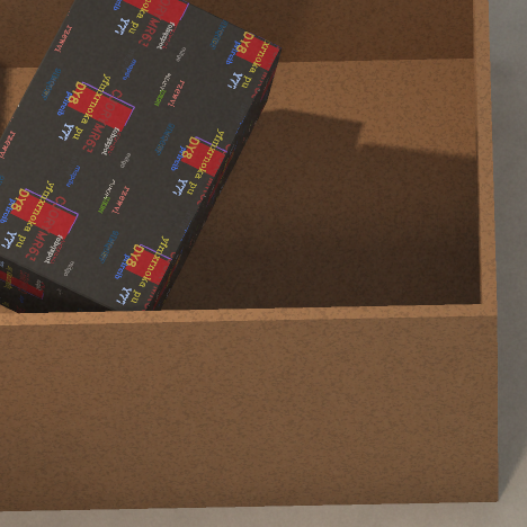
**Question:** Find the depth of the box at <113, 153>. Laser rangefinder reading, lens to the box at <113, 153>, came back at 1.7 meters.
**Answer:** 1.7 meters

